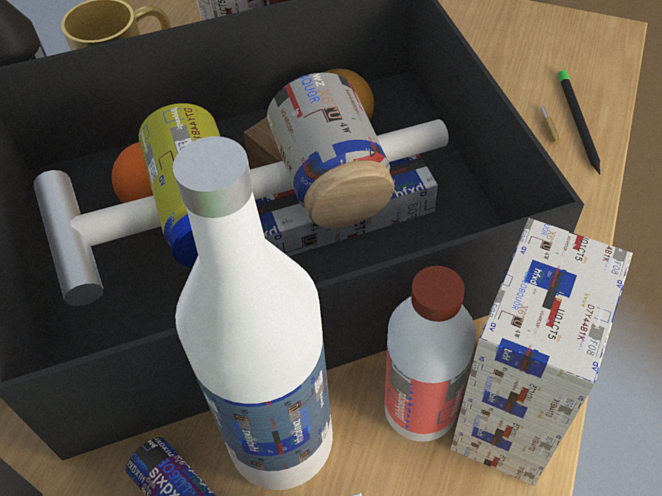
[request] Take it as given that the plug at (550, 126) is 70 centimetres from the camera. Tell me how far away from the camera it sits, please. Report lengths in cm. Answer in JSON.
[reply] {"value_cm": 70}
